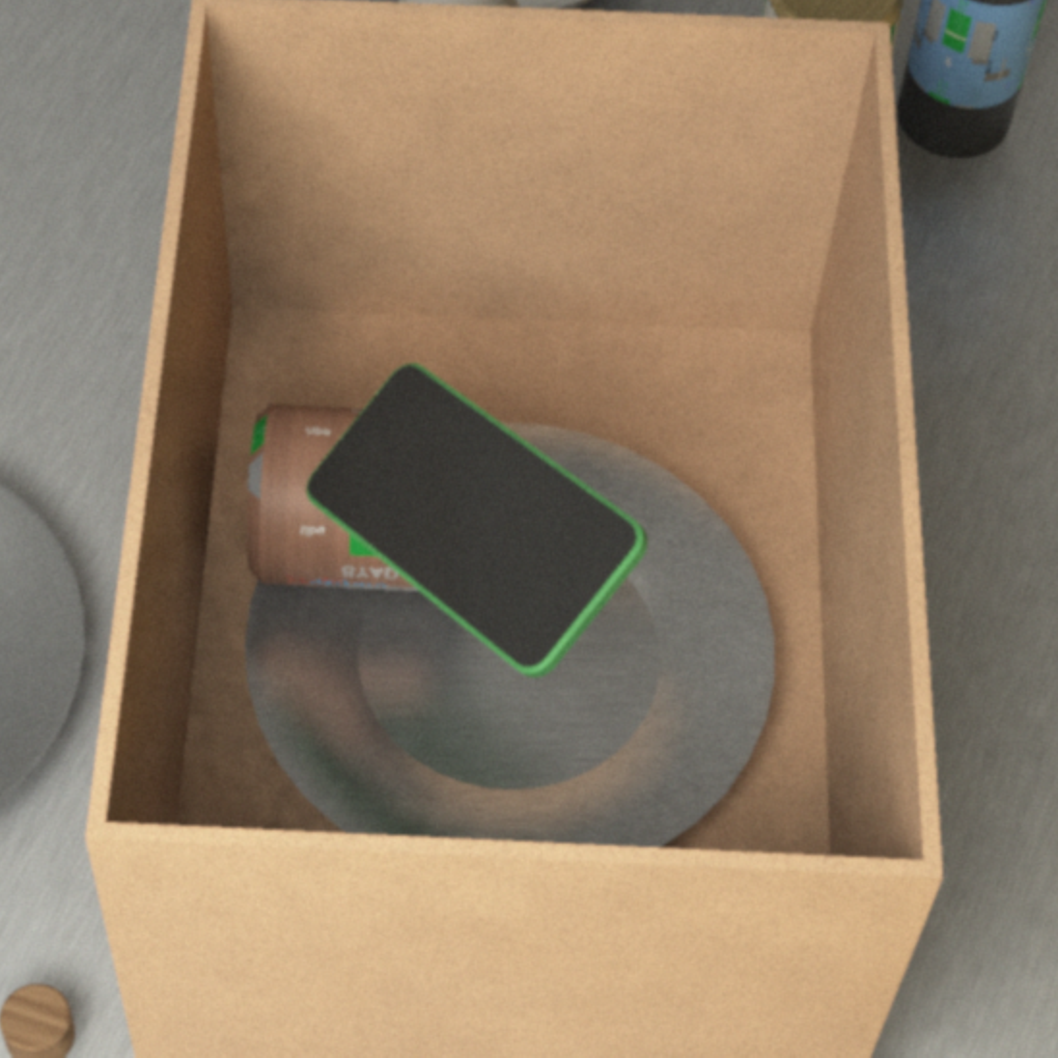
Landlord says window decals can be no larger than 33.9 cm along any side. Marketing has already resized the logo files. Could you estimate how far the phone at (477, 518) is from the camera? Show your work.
Real size ≈ 7.5 cm
Edges: (418, 588), (532, 446)
Apparent size = √((532 - 418)² + (588 - 446)²) = 182 px
Focal length ≈ 2690 px
Distance = focal length × real size / apparent size = 2690 × 7.5 / 182 = 110.9 cm
